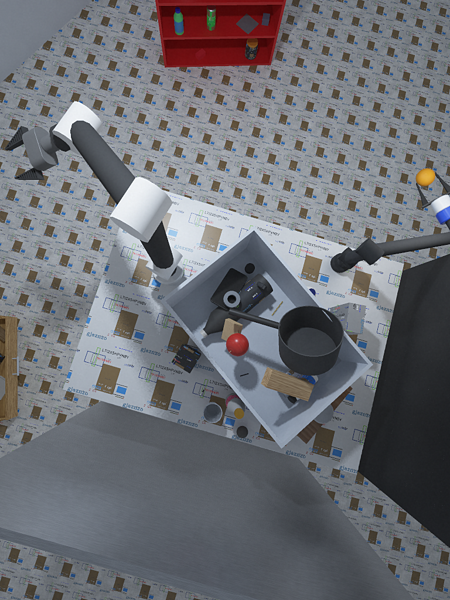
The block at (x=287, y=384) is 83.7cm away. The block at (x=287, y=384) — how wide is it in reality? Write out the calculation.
Depth ~ 83.7 cm (from the question)
Edges: (284, 393), (290, 375)
Apparent size = sqrt((290 - 284)**2 + (393 - 375)**2) = 19 px
Focal length ~ 340 px
Actual size = depth * apparent size / focal length = 83.7 * 19 / 340 = 4.7 cm
